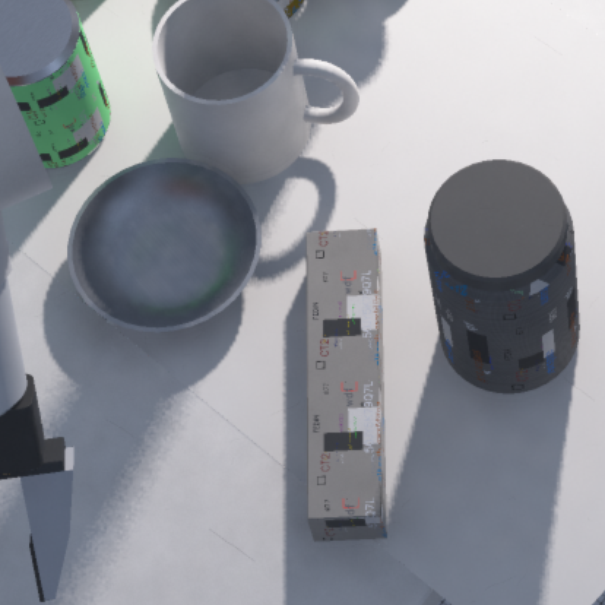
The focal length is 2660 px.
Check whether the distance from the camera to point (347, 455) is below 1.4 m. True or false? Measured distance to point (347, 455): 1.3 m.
true
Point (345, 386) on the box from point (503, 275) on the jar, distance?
0.13 m
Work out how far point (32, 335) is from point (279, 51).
0.2 m
